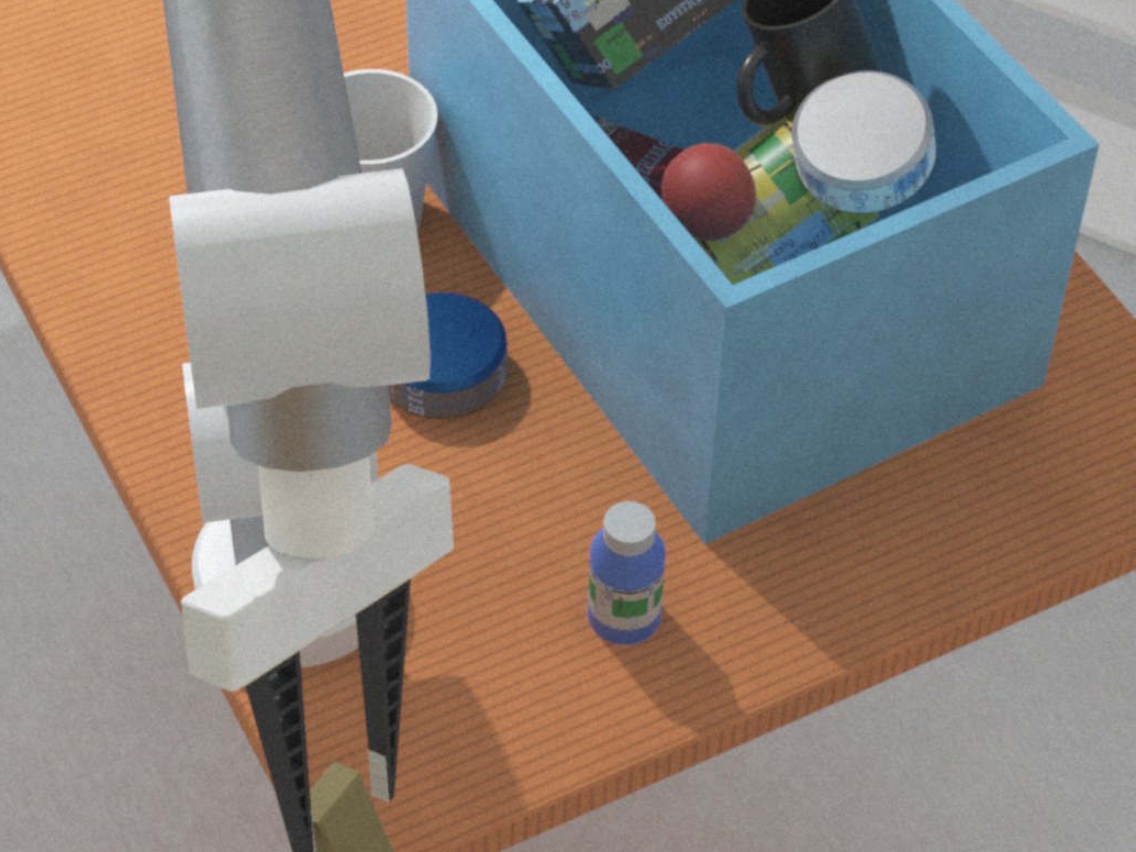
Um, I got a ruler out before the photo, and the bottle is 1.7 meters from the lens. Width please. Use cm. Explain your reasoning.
Depth = 170.0 cm (as stated)
Edges: (589, 571), (663, 575)
Size in pixels = √((663 - 589)² + (575 - 571)²) = 74 px
Focal length ≈ 2750 px
Real size = depth · size in pixels / focal length = 170.0 · 74 / 2750 = 4.6 cm
